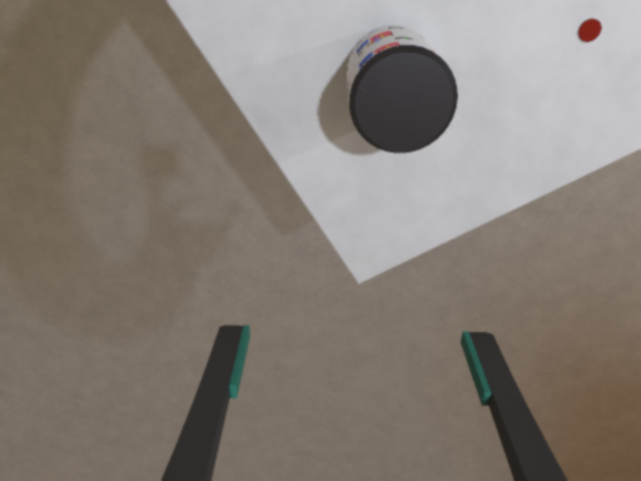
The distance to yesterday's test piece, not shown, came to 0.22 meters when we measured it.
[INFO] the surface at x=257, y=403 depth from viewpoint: 1.85 meters
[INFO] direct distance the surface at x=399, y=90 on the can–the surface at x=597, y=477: 2.16 meters
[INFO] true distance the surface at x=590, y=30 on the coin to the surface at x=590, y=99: 0.06 meters
